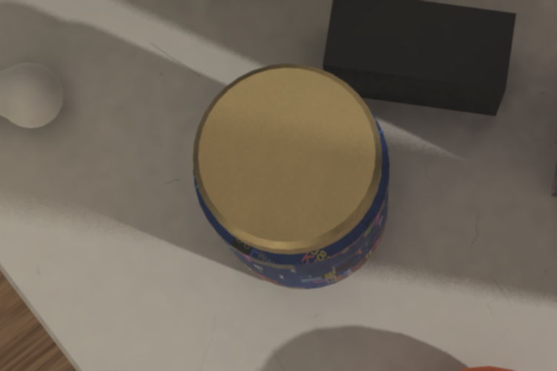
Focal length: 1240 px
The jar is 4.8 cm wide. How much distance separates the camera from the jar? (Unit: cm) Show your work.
True span = 4.8 cm (your figure)
Opposite edges: (218, 233), (374, 116)
Span in pixels = sqrt((374 - 218)^2 + (233 - 116)^2) = 195 px
Distance from the camera = focal length * true span / span in pixels = 1240 * 4.8 / 195 = 30.5 cm
